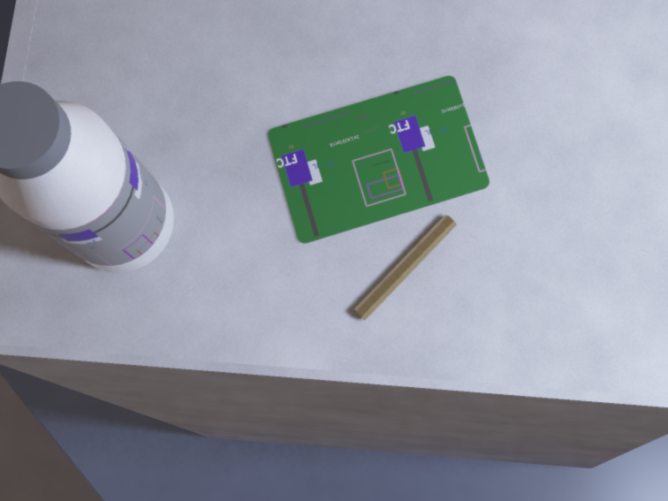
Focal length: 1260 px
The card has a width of 5.4 centimeters.
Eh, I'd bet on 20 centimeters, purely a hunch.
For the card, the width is 5.4 centimeters.
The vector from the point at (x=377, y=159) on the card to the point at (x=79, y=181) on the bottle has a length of 14.8 centimeters.
